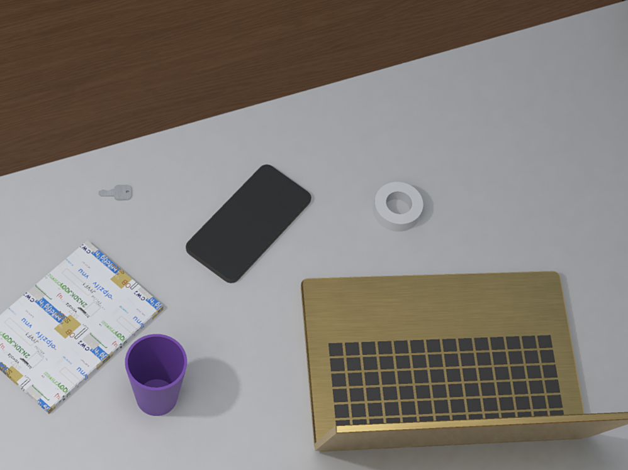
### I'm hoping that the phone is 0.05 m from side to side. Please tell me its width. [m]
0.08

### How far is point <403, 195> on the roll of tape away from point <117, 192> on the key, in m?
0.34

